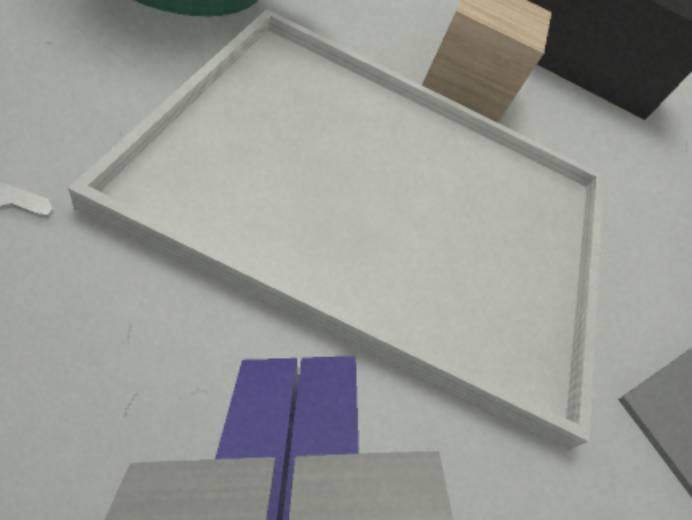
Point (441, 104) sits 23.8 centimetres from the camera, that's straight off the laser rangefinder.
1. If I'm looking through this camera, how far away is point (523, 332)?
About 18.2 centimetres
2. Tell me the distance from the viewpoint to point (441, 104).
23.8 centimetres
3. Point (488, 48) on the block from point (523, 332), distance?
About 13.2 centimetres
